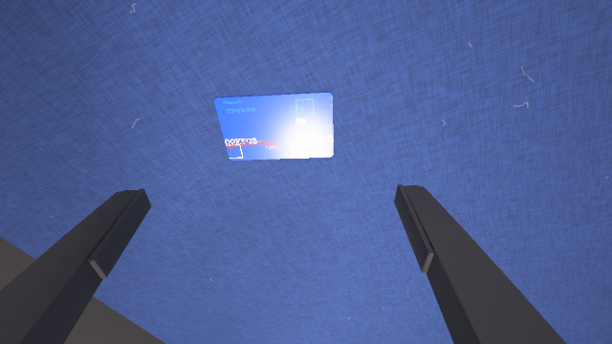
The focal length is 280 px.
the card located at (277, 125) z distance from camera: 215 mm.
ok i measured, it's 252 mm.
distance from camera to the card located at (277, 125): 252 mm.
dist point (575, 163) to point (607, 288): 242 mm.
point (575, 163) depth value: 264 mm.
